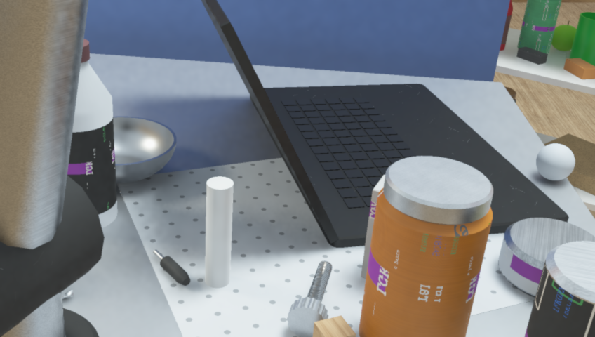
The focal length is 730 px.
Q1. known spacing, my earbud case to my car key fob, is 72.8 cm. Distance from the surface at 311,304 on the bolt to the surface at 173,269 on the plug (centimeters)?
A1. 12.4 cm

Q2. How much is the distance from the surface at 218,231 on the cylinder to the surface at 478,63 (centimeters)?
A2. 70.2 cm

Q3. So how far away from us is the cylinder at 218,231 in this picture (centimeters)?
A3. 55.8 cm

